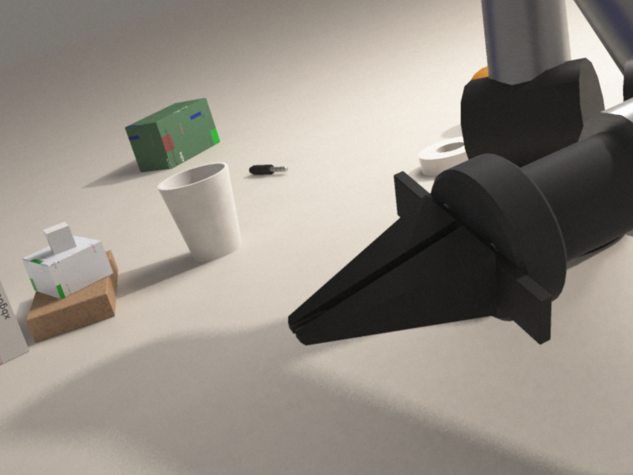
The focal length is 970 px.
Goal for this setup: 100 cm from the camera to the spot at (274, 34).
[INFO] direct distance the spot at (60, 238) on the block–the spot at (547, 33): 49.1 cm
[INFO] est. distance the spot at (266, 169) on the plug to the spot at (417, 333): 58.9 cm
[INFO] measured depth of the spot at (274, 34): 283.2 cm
